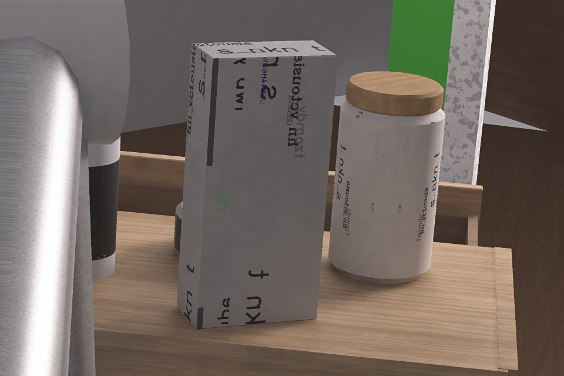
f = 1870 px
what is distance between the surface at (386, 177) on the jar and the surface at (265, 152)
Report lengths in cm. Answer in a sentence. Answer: Measured in 3D, the distance from the surface at (386, 177) on the jar to the surface at (265, 152) is 12.7 cm.
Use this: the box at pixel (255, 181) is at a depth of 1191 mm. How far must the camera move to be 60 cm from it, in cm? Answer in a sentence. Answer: Going by the figure you gave, it's 59.1 cm.
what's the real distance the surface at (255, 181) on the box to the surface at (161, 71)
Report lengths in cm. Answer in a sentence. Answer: The distance from the surface at (255, 181) on the box to the surface at (161, 71) is 437.4 cm.
